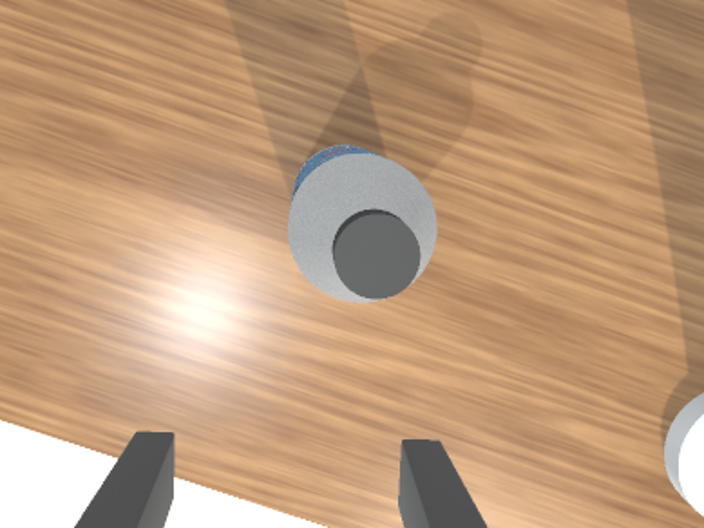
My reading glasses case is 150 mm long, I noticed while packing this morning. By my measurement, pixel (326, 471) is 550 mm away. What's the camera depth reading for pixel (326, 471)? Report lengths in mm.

550 mm

